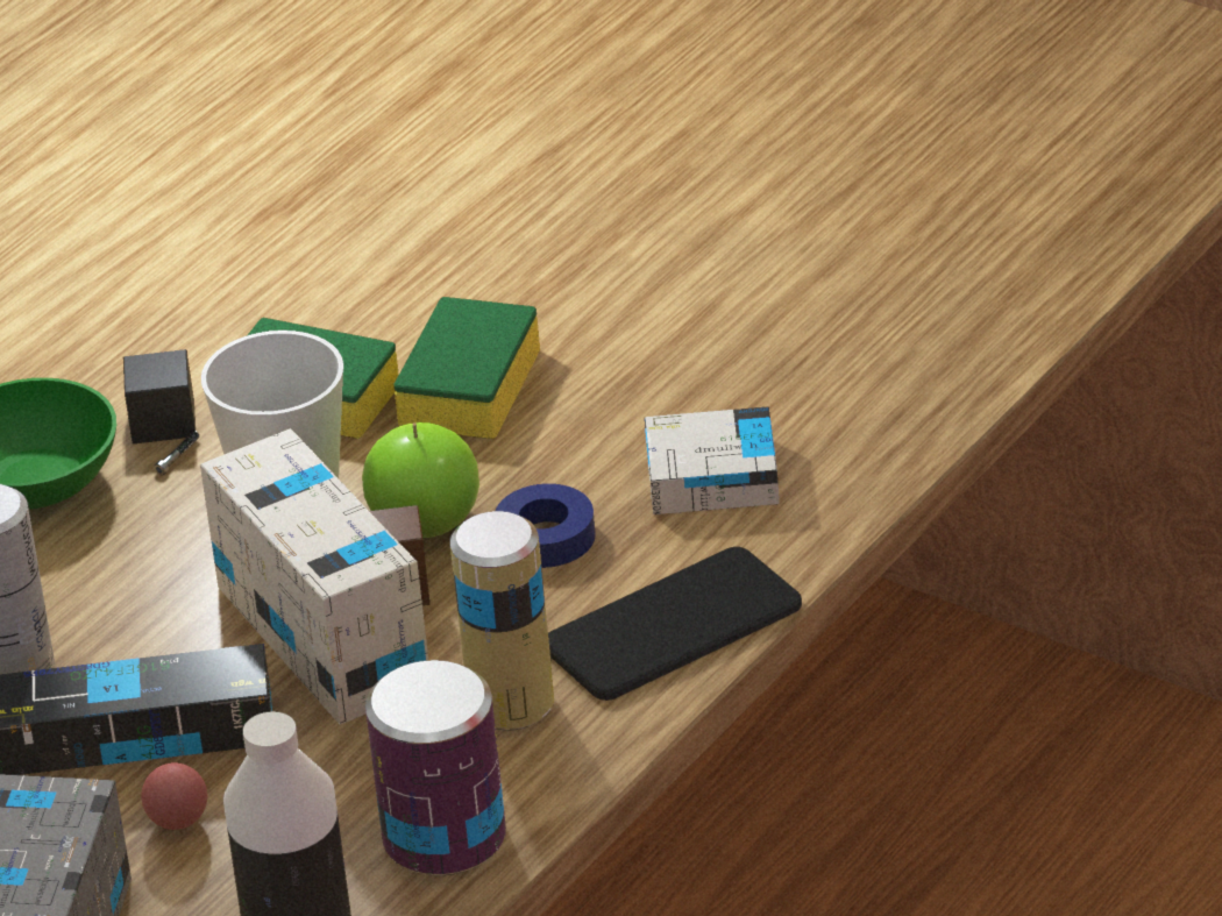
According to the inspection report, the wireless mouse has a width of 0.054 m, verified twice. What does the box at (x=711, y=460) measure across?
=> 0.08 m.
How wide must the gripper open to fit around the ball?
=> 0.04 m.
